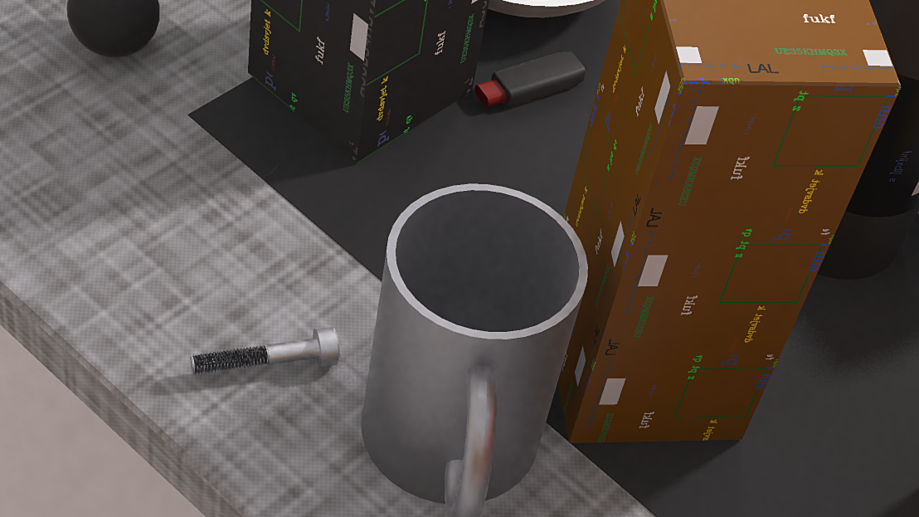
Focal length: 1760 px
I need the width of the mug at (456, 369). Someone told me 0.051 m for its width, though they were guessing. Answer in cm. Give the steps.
Depth ~ 61.3 cm
Opposite edges: (375, 327), (557, 380)
Span in the image = sqrt((557 - 375)**2 + (380 - 327)**2) = 190 px
Actual span = depth * span in the image / focal length = 61.3 * 190 / 1760 = 6.6 cm
